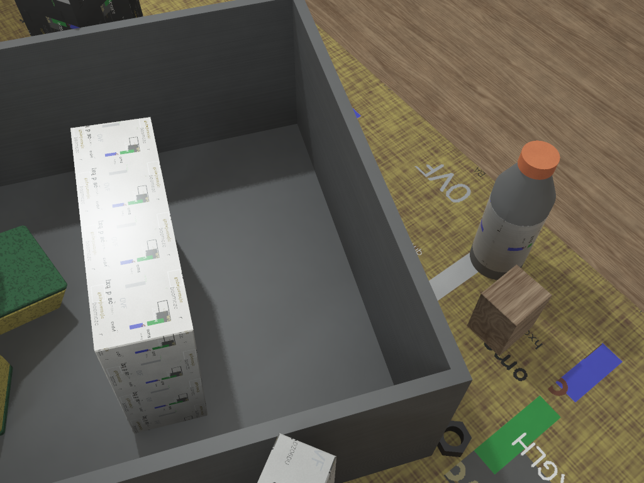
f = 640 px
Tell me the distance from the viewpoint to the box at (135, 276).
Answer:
Roughly 437 millimetres.
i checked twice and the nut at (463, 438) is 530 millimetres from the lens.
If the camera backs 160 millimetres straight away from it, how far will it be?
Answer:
Going by the figure you gave, it's 690 millimetres.
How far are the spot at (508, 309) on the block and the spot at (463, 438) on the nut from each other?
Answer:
Straight line: 112 millimetres.
